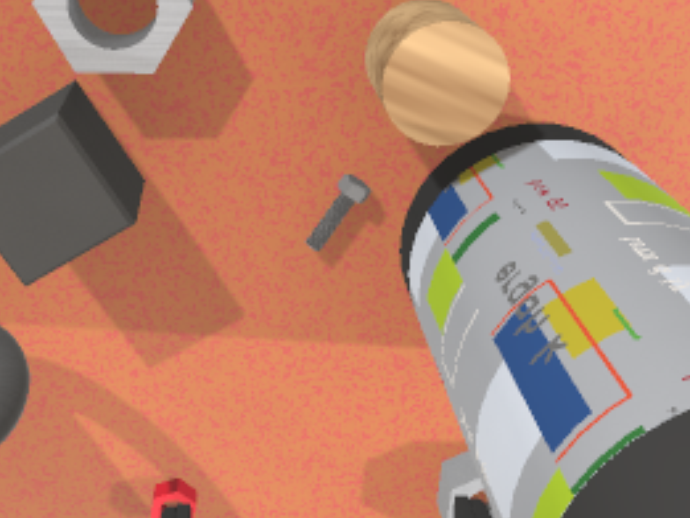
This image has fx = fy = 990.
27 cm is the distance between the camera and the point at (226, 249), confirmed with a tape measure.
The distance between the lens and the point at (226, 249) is 27 cm.
